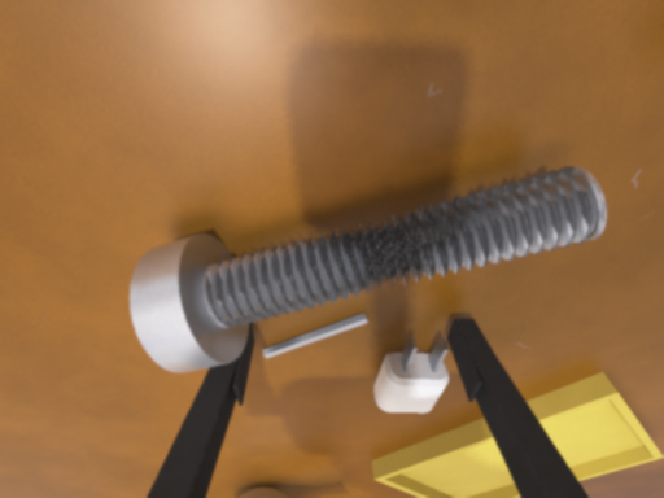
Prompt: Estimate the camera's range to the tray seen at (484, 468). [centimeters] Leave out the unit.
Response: 23.9

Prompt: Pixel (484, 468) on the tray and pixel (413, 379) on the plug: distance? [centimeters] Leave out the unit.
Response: 15.7

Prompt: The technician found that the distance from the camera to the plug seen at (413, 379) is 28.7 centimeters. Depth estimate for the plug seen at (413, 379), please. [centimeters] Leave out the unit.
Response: 28.7

